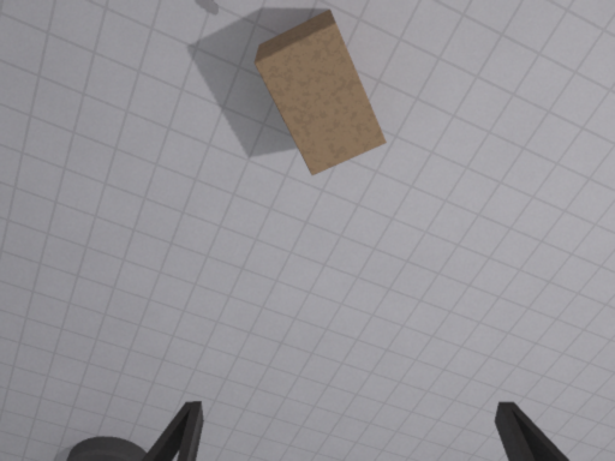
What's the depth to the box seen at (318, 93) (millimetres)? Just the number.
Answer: 341
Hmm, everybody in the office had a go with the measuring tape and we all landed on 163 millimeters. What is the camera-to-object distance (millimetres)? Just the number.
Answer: 163
